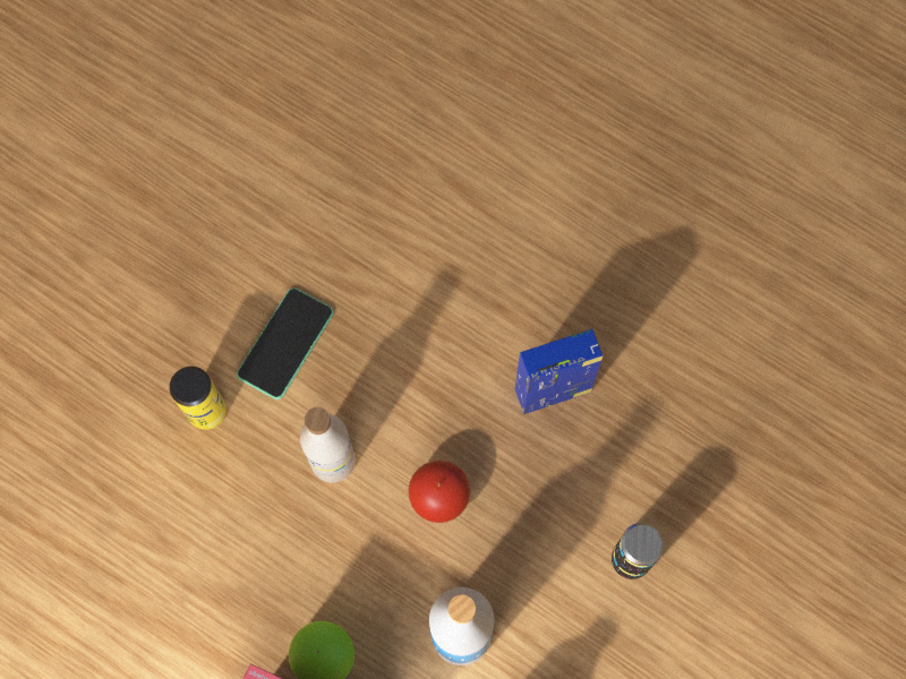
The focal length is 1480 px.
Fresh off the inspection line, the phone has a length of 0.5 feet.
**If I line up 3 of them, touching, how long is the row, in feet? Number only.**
1.5

